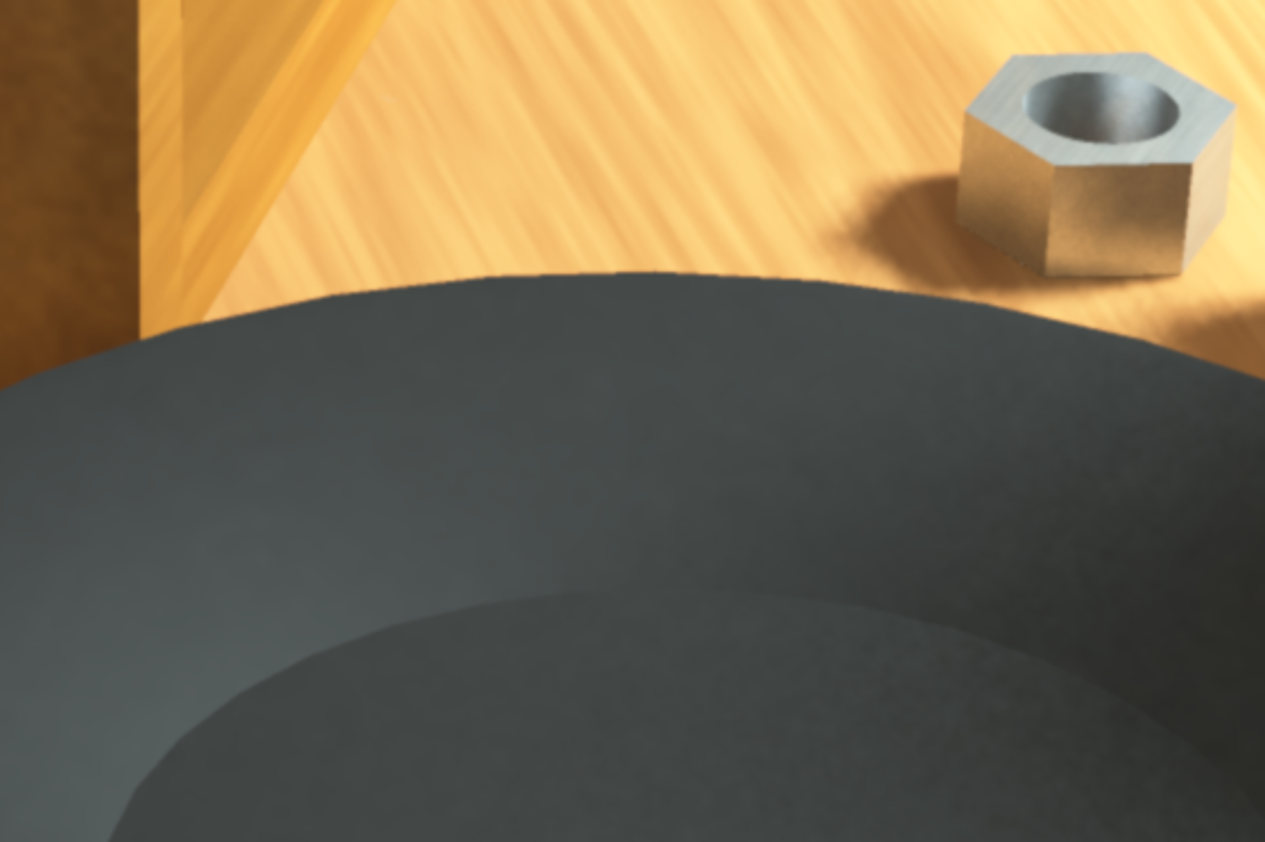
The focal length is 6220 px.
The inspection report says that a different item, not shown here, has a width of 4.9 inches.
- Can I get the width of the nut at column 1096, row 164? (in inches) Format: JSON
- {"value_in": 1.1}
